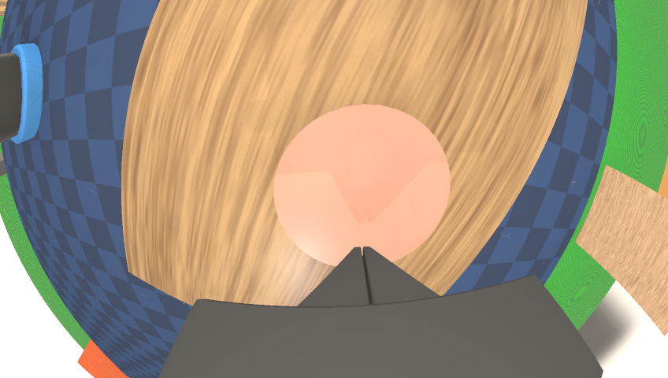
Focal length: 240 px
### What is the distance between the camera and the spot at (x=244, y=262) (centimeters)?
13.4 cm

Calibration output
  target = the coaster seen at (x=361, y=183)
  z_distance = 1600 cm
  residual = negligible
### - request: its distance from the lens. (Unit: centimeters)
1600 cm can't be right. It looks like about 11.2 cm.

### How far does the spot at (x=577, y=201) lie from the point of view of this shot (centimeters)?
12.9 cm

